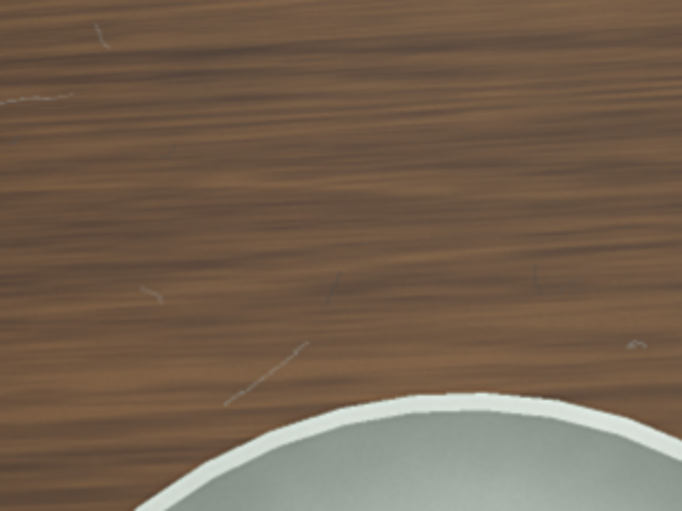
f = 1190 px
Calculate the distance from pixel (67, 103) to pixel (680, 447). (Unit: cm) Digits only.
21
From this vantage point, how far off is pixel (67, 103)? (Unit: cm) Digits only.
32
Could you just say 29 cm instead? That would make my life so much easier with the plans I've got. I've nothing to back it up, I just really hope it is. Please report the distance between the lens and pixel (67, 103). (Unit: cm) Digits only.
32
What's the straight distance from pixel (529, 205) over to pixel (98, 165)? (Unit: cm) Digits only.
11
